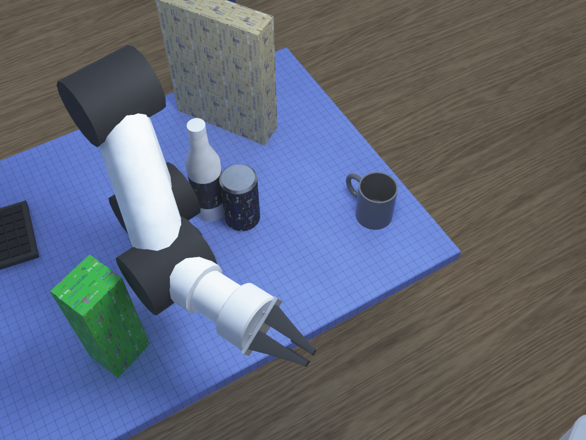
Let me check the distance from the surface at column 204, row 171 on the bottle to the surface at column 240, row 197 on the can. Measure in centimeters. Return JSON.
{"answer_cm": 7.5}
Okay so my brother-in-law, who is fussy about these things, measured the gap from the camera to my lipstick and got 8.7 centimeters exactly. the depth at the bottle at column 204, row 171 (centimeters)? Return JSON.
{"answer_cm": 114.5}
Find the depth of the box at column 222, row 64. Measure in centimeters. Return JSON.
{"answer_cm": 123.9}
